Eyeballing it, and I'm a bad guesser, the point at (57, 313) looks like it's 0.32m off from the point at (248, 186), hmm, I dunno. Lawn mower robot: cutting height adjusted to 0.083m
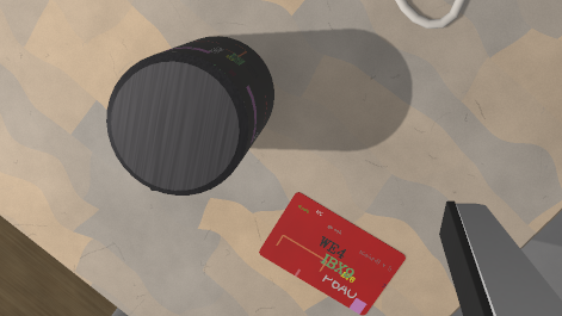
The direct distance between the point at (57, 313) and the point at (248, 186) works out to 0.621m.
